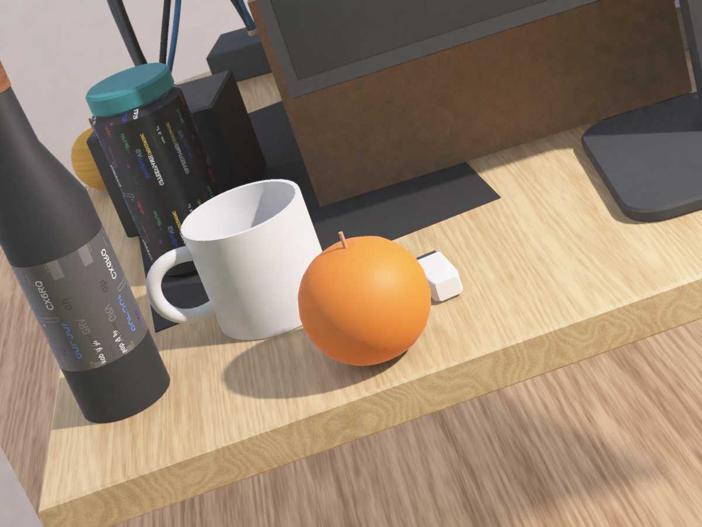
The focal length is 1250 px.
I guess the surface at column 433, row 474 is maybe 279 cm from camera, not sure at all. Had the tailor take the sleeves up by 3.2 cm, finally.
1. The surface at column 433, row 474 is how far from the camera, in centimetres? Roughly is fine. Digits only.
177
